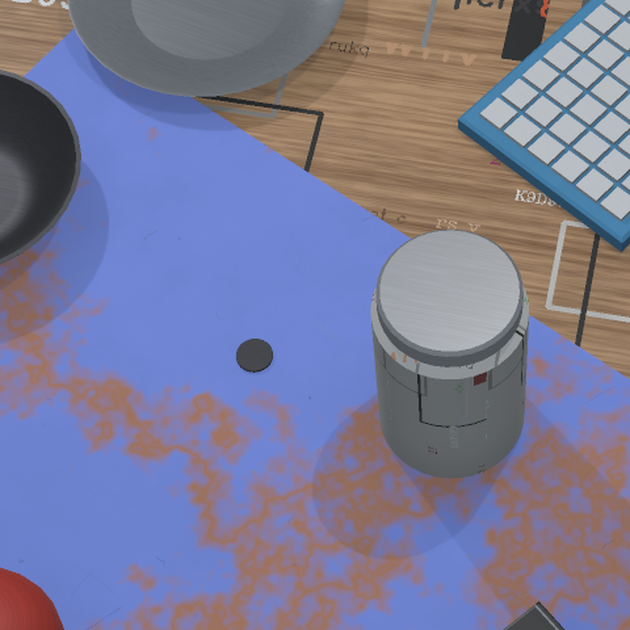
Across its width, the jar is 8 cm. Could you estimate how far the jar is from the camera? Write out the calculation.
Actual span ≈ 8.0 cm (your figure)
Edge pixels: (374, 353), (526, 353)
Span in the image = 526 − 374 = 152 px
Focal length ≈ 2170 px
Depth = focal length × actual span / span in the image = 2170 × 8.0 / 152 = 114.2 cm
